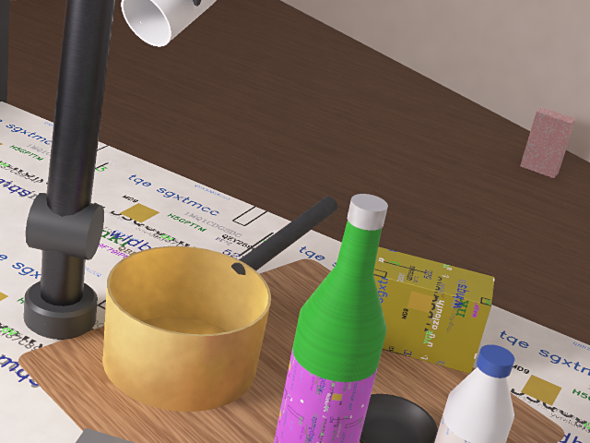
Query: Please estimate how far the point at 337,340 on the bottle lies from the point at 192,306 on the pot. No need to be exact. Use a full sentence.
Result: The Euclidean distance from the point at 337,340 on the bottle to the point at 192,306 on the pot measures 35 cm.
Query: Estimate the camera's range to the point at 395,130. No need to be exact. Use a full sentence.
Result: Measured from the camera, the point at 395,130 is 340 cm away.
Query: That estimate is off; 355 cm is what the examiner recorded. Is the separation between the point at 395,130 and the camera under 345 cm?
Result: No.
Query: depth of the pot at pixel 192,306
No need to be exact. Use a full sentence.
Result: The camera sees the pot at pixel 192,306 at a depth of 117 cm.
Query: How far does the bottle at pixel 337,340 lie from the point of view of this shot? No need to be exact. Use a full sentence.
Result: In camera coordinates, the bottle at pixel 337,340 has a depth of 84 cm.
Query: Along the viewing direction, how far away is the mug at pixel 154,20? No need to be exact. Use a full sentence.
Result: The mug at pixel 154,20 sits 134 cm from the camera.
